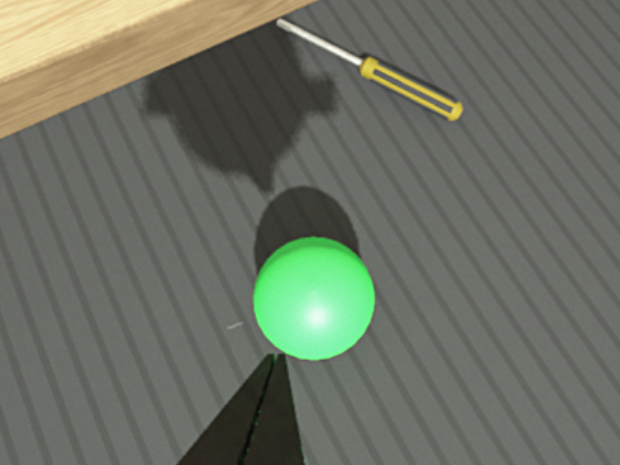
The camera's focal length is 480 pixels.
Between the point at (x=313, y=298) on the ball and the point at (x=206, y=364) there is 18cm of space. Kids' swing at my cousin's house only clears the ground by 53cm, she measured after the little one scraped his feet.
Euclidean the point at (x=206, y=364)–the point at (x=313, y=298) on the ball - 18cm
